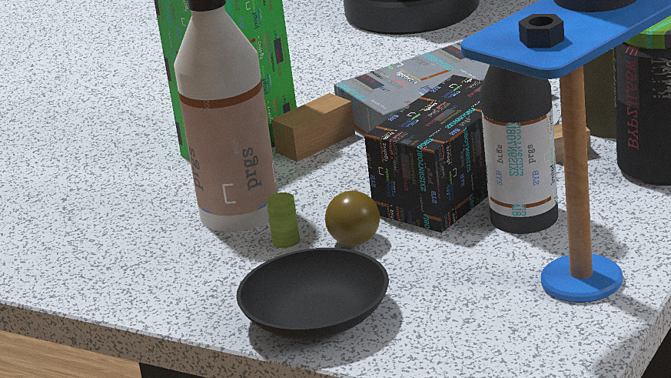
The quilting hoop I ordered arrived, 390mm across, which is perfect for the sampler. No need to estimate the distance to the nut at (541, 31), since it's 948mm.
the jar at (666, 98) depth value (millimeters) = 1140
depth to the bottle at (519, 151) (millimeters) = 1109
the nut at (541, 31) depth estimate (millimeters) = 948
